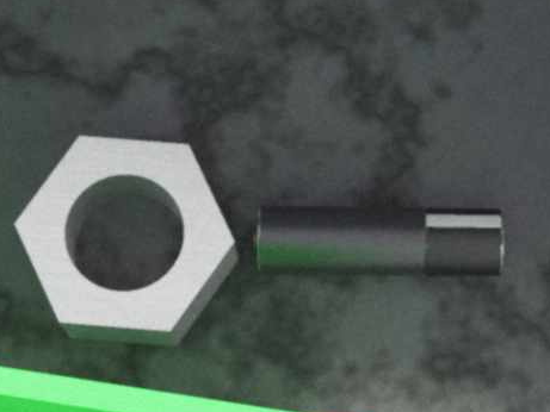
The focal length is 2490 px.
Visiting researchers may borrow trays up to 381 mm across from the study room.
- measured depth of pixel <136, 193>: 523 mm.
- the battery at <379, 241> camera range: 507 mm.
